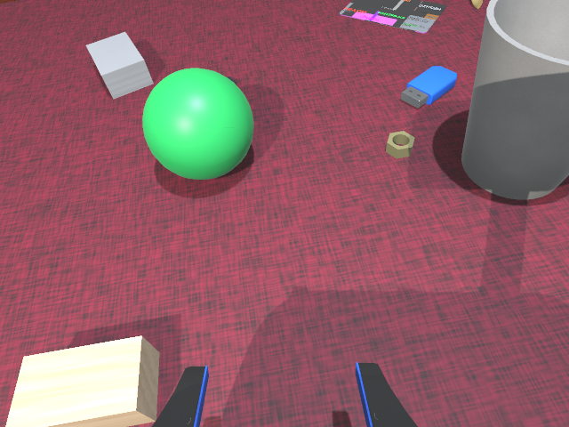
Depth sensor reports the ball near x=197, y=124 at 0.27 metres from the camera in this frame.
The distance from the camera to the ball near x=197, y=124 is 0.27 metres.
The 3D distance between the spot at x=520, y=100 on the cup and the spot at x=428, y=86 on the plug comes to 0.145 metres.
